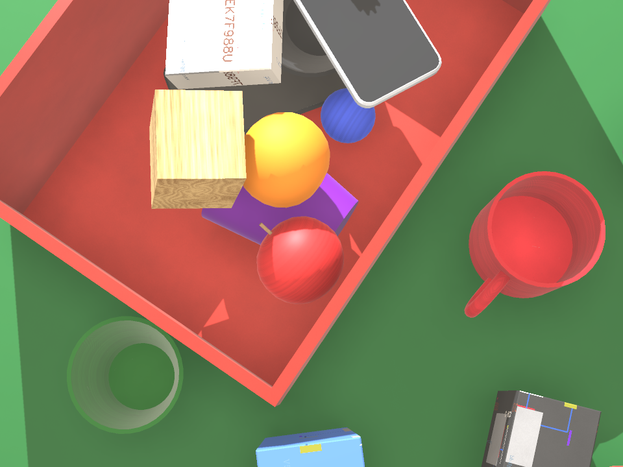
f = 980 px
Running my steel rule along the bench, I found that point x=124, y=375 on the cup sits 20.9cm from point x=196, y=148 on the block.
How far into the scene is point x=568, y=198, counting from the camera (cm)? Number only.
68.4
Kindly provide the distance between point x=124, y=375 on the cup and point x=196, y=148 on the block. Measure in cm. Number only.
20.9
